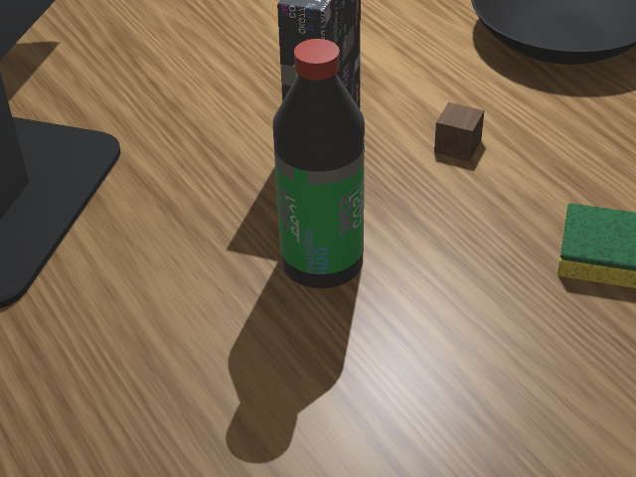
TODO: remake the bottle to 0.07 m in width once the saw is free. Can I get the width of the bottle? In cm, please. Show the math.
Distance from the camera ≈ 75.6 cm
Opposite edges: (275, 163), (364, 163)
Span in pixels = 364 − 275 = 89 px
Focal length ≈ 1070 px
Physical span = distance from the camera × span in pixels / focal length = 75.6 × 89 / 1070 = 6.3 cm
